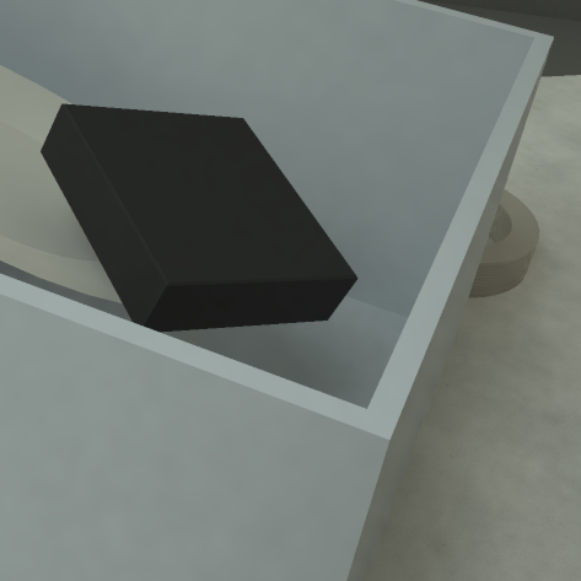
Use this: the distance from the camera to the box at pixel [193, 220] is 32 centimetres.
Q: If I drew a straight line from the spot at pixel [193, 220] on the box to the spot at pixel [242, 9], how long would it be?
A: about 15.4 centimetres
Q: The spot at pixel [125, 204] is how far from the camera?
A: about 30.9 centimetres
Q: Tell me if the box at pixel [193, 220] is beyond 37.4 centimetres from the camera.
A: nope
